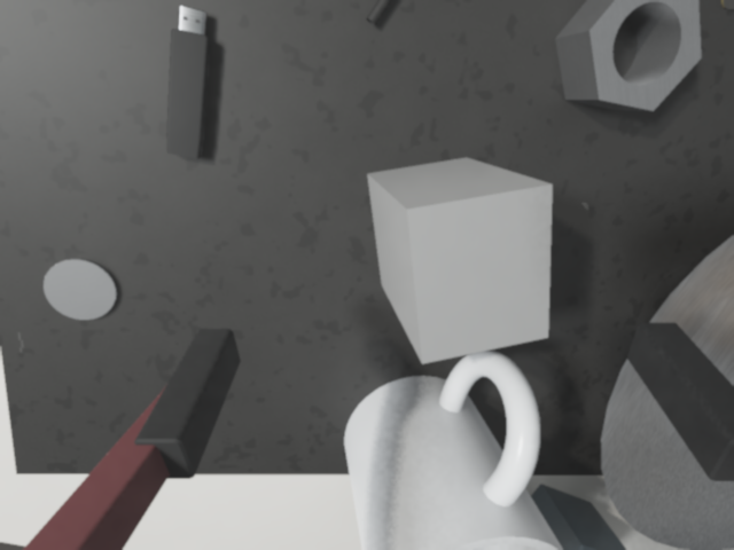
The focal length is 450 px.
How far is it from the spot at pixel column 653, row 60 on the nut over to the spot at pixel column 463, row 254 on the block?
4.5 inches.
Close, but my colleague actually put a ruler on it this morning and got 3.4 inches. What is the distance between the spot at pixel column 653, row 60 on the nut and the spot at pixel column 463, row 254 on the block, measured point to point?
3.4 inches.
